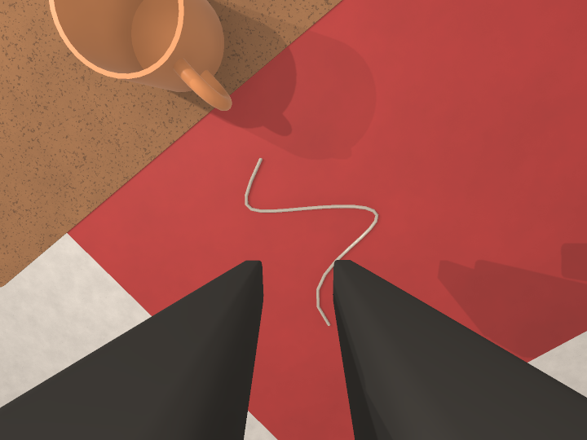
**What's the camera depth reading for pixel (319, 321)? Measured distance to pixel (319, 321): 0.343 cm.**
0.343 cm can't be right. It looks like about 0.343 m.

